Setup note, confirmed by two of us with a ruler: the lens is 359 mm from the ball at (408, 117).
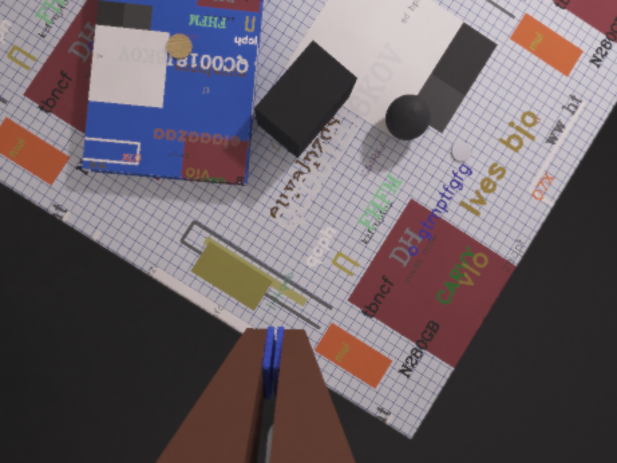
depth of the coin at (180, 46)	369 mm
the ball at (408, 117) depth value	359 mm
